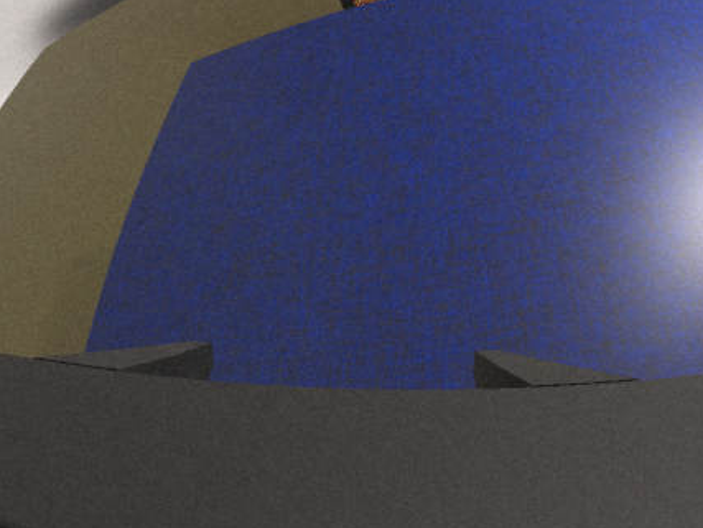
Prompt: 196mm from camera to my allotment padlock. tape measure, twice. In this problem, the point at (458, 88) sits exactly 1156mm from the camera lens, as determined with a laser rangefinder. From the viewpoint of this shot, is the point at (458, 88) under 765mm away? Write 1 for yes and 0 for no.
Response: 0

